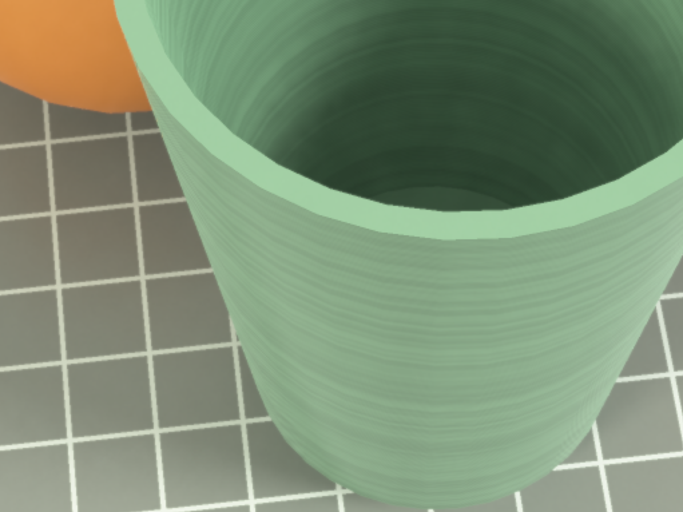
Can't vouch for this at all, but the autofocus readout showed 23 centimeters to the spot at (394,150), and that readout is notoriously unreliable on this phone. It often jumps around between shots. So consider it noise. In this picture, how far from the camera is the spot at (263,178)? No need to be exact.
23 centimeters.
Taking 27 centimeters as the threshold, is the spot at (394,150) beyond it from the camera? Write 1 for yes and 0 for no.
1
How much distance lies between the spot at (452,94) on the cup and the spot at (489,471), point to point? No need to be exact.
5 centimeters.
